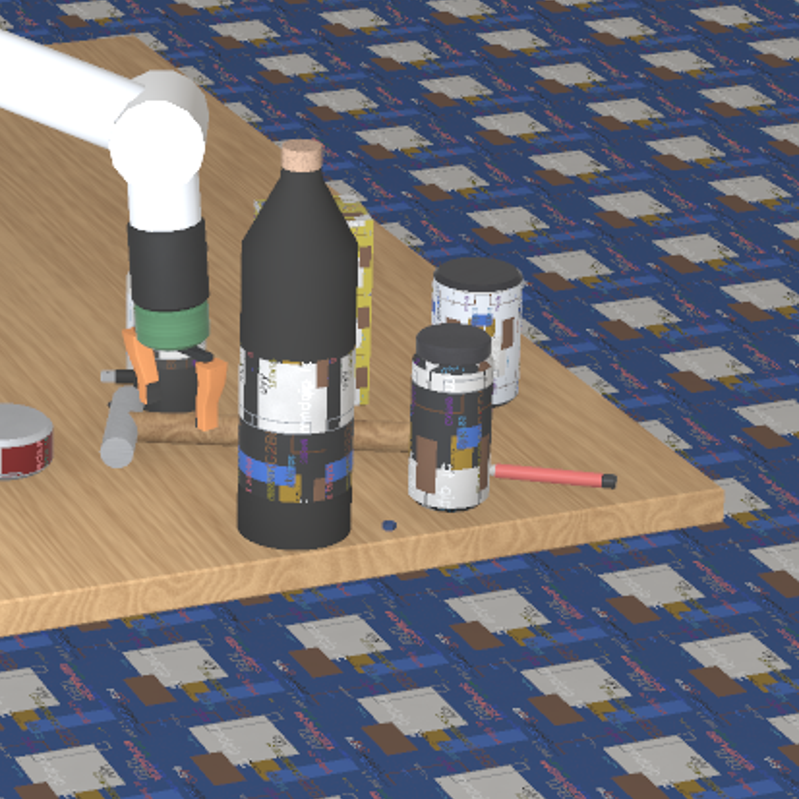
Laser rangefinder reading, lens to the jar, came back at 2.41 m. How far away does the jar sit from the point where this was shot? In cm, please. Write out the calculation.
Distance ≈ 241.0 cm (as stated)
No estimate is needed, so the answer is 241.0 cm.
